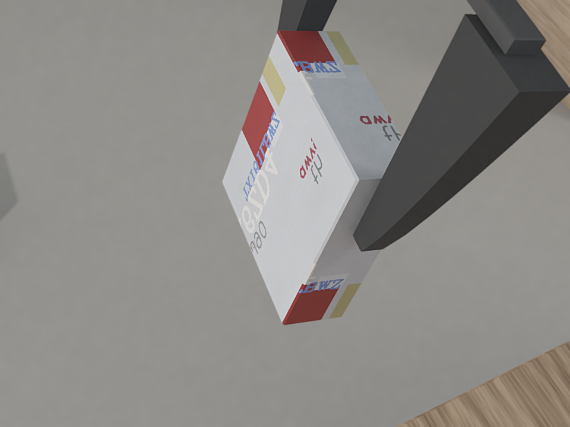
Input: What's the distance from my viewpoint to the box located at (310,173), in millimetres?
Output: Around 334mm.
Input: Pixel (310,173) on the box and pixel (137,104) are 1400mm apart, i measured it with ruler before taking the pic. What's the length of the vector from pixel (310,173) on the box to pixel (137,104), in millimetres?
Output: It's 1400mm.
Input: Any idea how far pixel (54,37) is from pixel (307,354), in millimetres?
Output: Straight line: 950mm.
